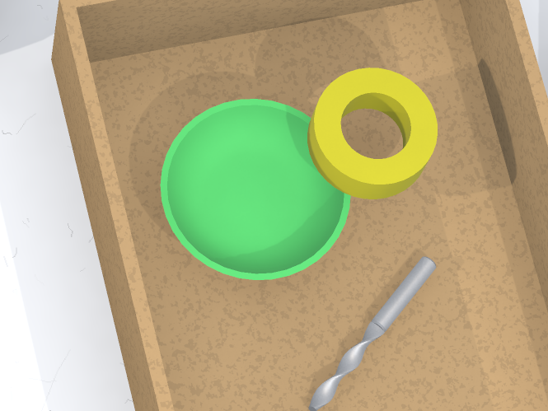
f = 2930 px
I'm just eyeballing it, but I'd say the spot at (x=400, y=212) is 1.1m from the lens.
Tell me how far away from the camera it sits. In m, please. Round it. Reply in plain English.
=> 1.3m from the camera.
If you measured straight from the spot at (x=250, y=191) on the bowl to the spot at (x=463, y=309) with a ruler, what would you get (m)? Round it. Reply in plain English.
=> Estimated: 0.1m.
